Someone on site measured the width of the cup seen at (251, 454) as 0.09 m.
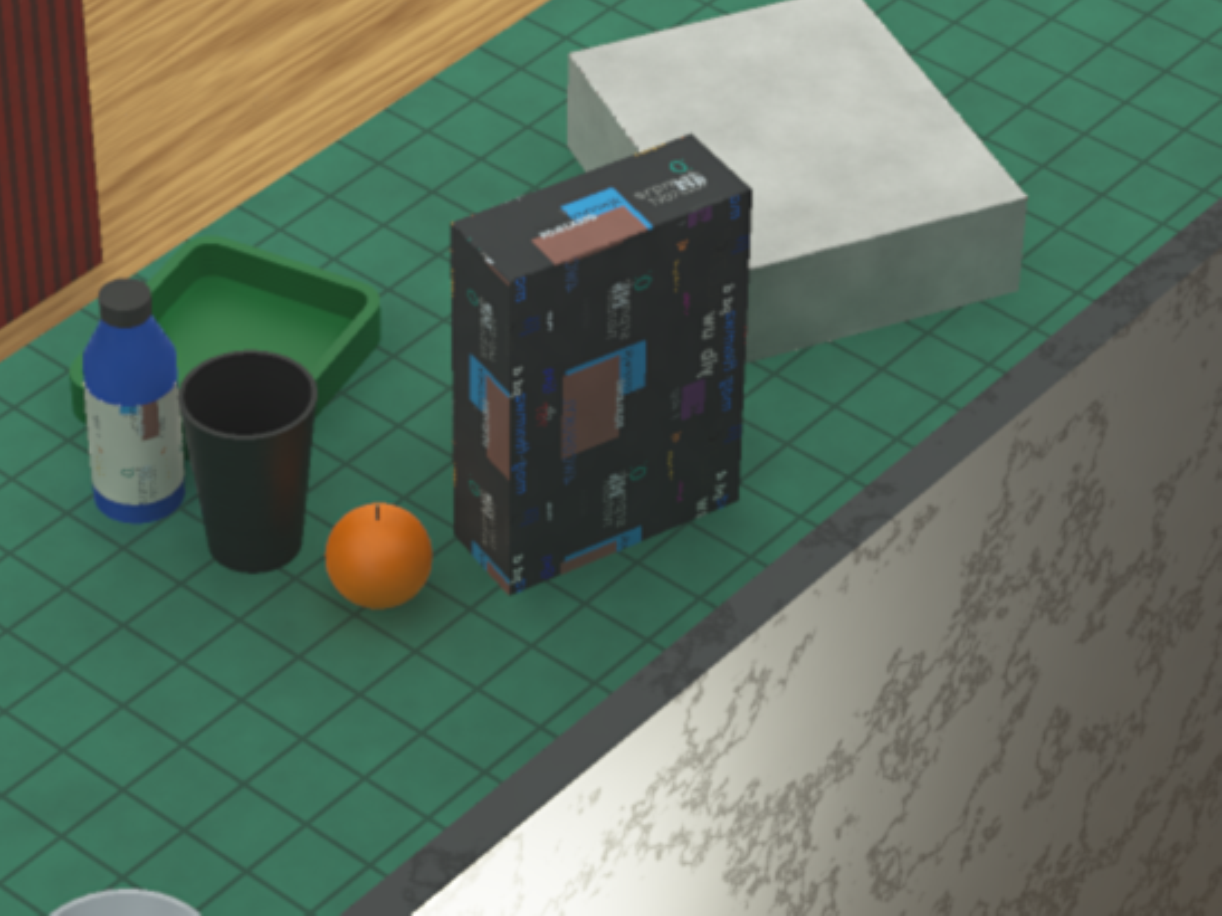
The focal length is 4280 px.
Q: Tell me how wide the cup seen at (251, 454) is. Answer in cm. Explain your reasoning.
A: True size = 9.0 cm (from the question)
There's nothing to calculate: the width is 9.0 cm.
